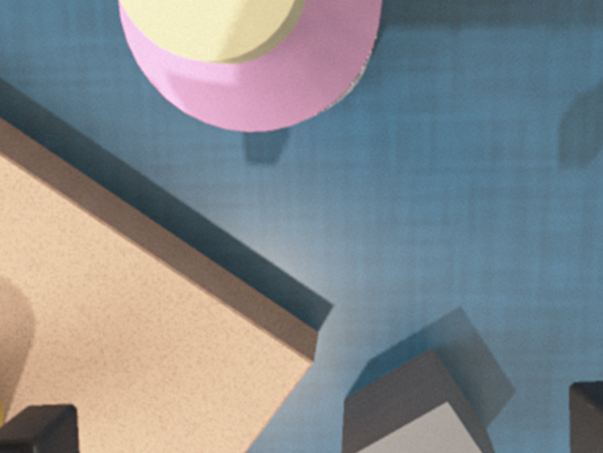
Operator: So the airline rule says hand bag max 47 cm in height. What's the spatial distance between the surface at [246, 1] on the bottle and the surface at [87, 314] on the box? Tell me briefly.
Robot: Around 14.9 cm.
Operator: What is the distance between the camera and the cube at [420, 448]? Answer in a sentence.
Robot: The camera is 19.4 cm from the cube at [420, 448].
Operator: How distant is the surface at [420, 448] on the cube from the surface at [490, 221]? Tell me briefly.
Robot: Around 8.3 cm, point to point.
